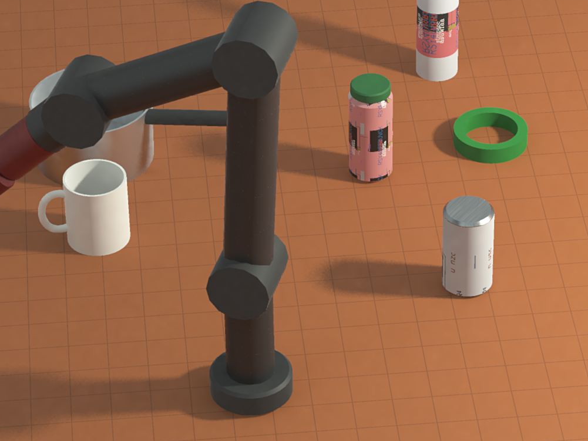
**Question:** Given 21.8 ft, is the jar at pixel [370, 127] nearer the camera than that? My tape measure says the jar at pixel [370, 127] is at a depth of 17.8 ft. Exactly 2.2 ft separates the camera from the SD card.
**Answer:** yes

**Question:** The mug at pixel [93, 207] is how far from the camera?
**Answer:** The depth is 17.3 ft.

